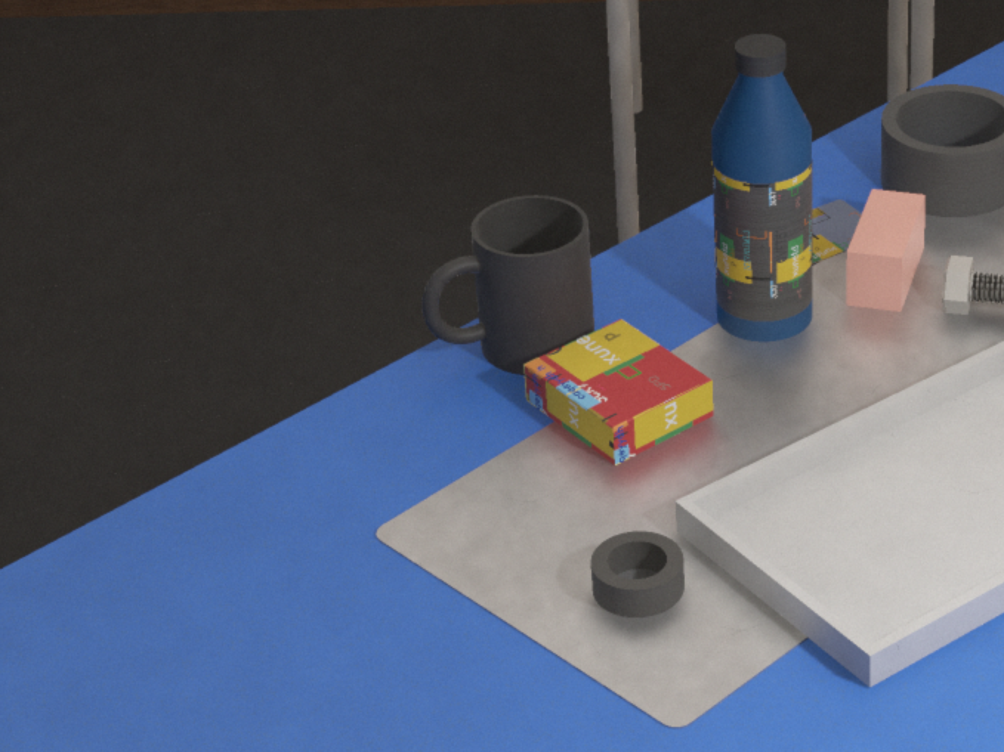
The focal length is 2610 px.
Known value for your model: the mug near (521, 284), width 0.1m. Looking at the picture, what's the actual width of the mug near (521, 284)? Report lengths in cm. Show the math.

Real size = 10.0 cm, as given
No estimate is needed, so the answer is 10.0 cm.
